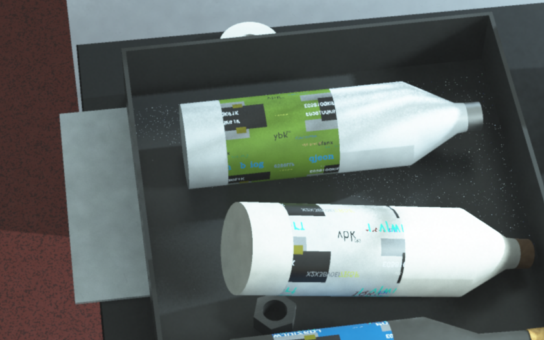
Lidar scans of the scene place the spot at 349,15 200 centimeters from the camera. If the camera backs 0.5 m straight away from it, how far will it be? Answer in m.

2.5 m

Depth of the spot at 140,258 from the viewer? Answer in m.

1.48 m

